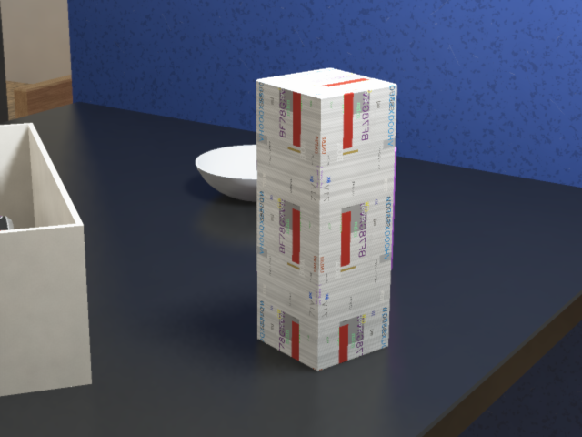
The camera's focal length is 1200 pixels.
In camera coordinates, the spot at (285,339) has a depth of 0.9 m.
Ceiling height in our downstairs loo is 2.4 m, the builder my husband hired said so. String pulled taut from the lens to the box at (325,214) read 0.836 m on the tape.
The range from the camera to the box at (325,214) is 0.836 m.
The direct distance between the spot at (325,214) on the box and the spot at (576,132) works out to 0.548 m.
